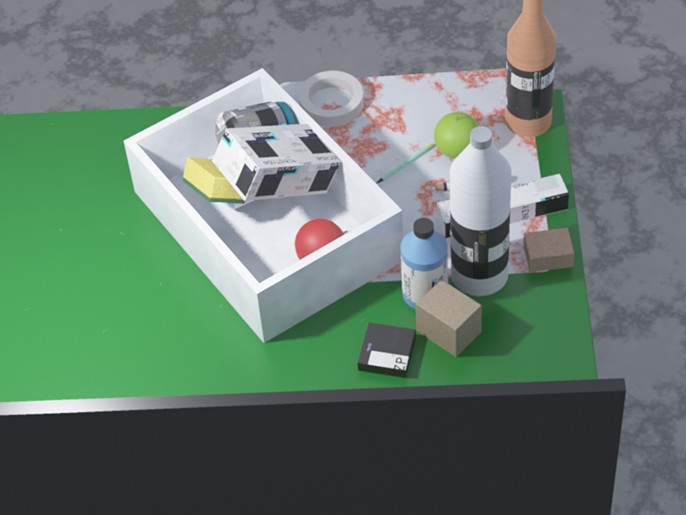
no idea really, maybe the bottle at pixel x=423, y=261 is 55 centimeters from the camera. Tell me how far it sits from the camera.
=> I'd say 256 centimeters.
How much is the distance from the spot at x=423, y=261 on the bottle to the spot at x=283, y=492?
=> Around 39 centimeters.
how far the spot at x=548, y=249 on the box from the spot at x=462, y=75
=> It's about 43 centimeters.
